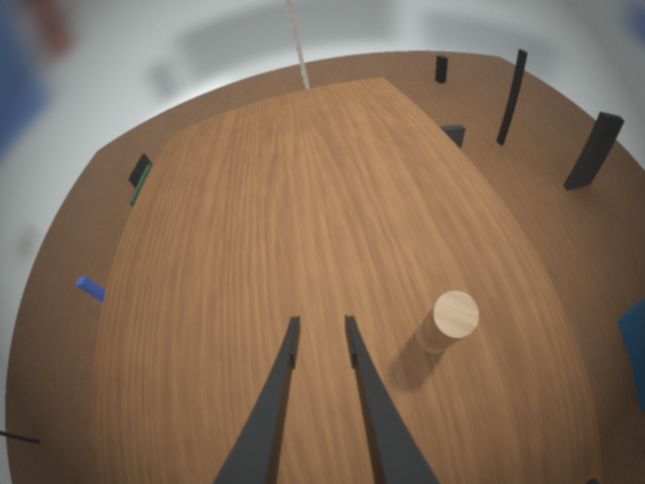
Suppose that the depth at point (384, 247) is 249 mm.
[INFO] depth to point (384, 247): 249 mm
